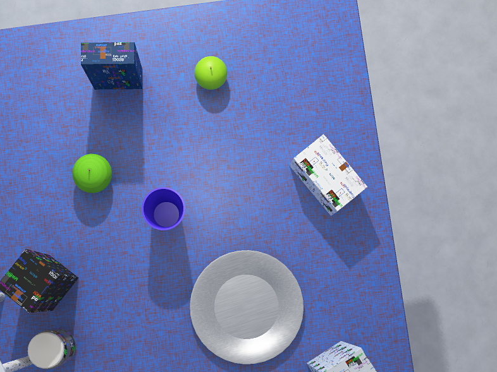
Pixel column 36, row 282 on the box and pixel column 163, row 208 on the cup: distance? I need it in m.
0.31 meters
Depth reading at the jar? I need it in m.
1.34 meters
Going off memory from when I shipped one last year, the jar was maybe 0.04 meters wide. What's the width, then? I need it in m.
0.06 meters
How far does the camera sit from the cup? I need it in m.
1.47 meters
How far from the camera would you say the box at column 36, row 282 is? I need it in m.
1.27 meters
